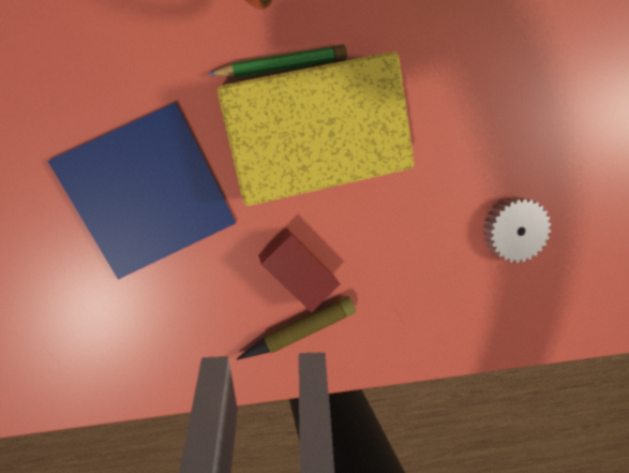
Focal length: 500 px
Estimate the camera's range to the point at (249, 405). 44.1 inches
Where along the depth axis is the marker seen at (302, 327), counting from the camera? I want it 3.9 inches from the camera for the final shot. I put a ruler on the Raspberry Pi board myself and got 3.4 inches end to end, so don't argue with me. 14 inches
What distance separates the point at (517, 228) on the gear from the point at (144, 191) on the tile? 10.4 inches
